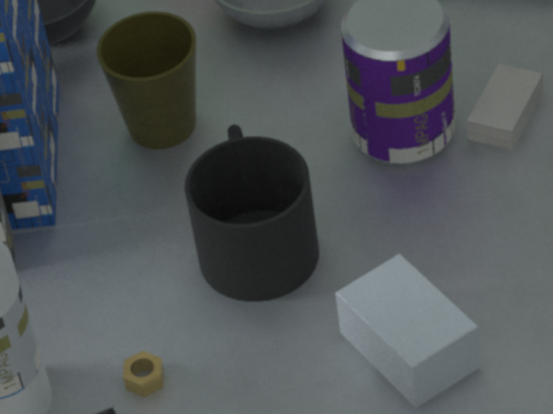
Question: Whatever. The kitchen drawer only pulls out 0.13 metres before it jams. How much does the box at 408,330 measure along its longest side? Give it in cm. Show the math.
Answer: Depth ≈ 133.8 cm
Endpoints: (359, 279), (459, 379)
Apparent size = √((459 - 359)² + (379 - 279)²) = 141 px
Focal length ≈ 2050 px
Physical size = depth · apparent size / focal length = 133.8 · 141 / 2050 = 9.2 cm
